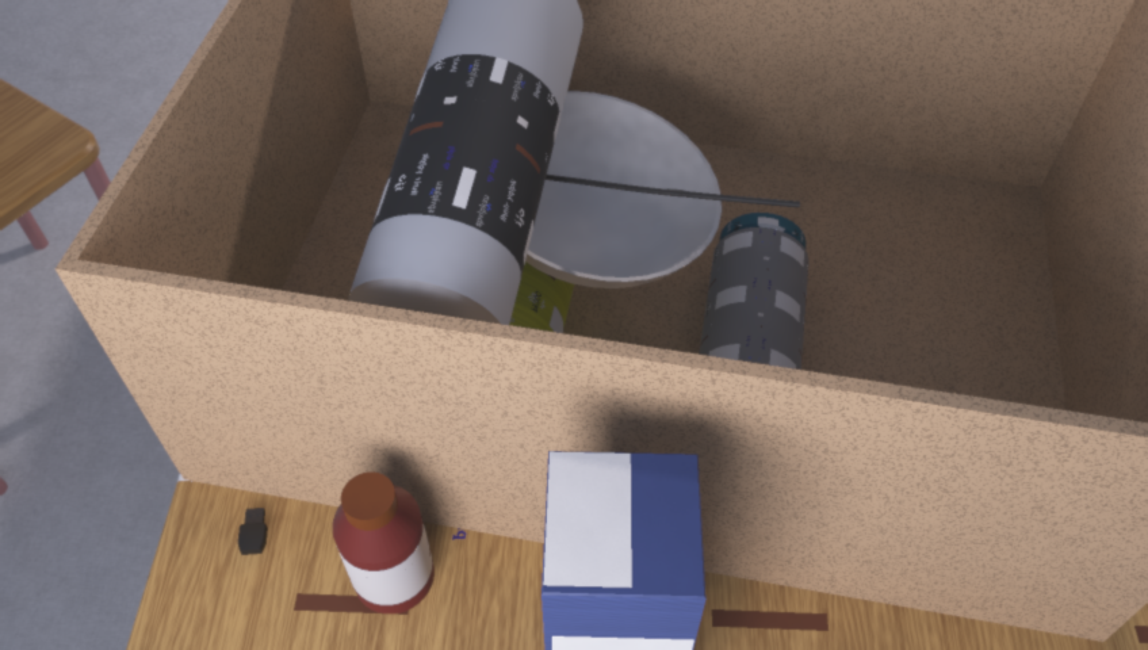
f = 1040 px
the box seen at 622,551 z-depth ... 18 inches
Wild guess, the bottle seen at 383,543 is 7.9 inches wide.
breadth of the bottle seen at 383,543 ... 1.9 inches
